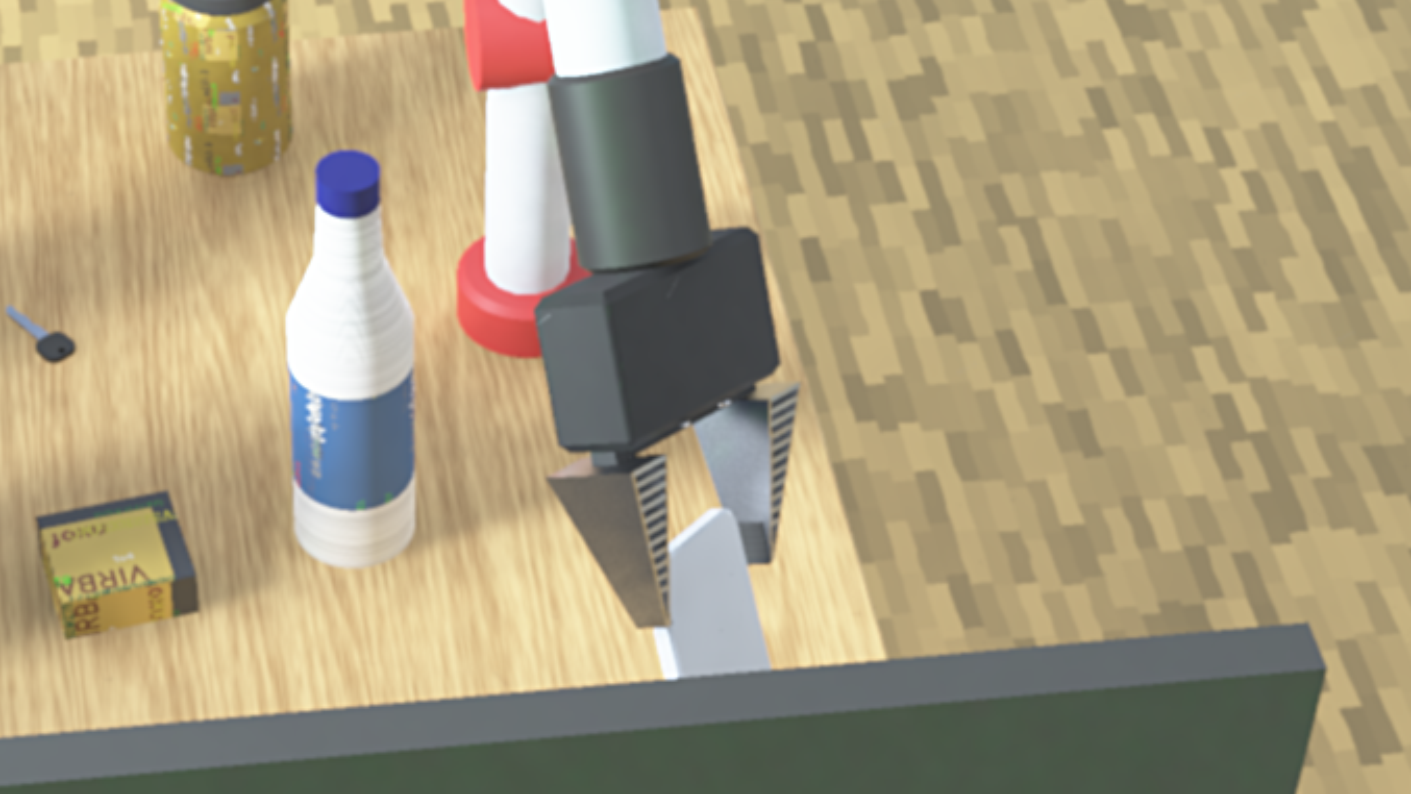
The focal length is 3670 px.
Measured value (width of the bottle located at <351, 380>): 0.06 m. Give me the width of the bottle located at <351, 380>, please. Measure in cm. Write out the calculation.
Physical size = 6.0 cm (from the question)
Answer: 6.0 cm
